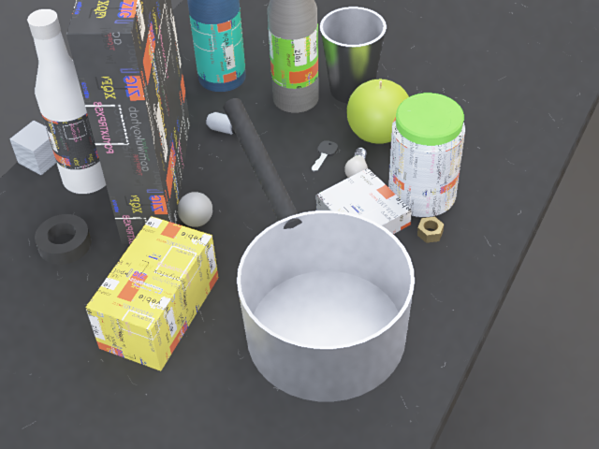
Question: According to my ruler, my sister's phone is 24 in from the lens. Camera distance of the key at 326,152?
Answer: Estimated at 44.8 in.

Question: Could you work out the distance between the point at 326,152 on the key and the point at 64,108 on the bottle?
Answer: Approximately 12.6 in.

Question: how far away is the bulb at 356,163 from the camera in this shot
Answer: Somewhere near 43 in.

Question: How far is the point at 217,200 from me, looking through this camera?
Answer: Roughly 43.1 in.

